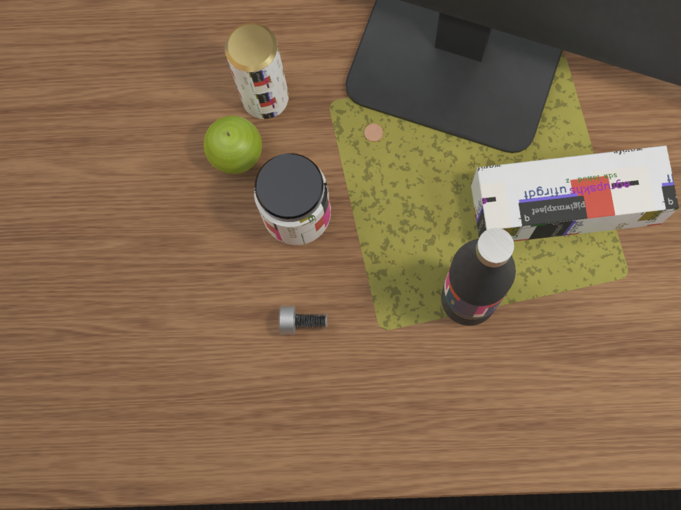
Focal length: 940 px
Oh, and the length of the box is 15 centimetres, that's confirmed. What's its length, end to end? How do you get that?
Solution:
Actual size = 15.0 cm (as stated)
So the length is 15.0 cm.
